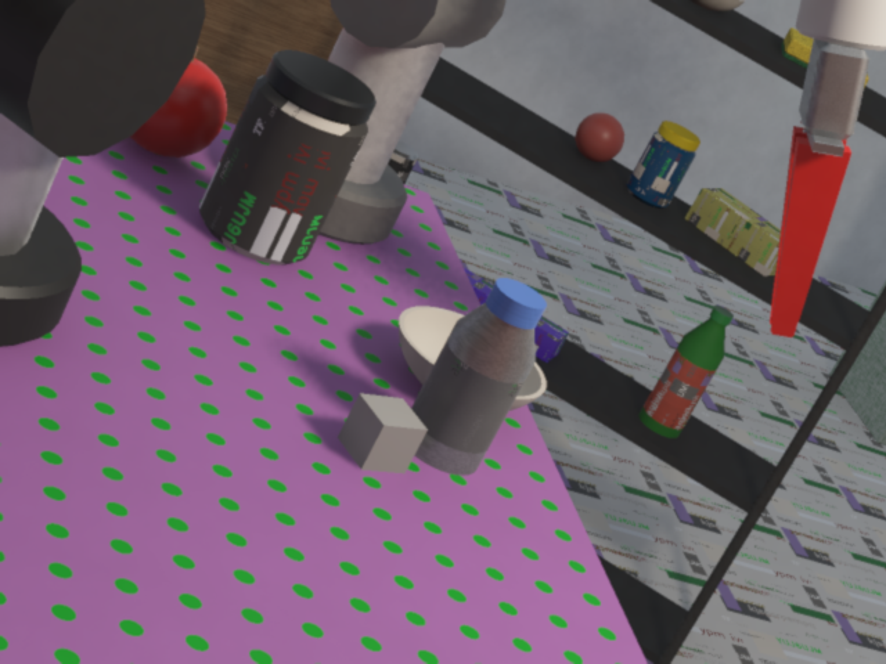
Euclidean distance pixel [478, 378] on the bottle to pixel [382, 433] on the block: 6.2 centimetres
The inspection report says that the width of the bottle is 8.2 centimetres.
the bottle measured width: 8.2 centimetres
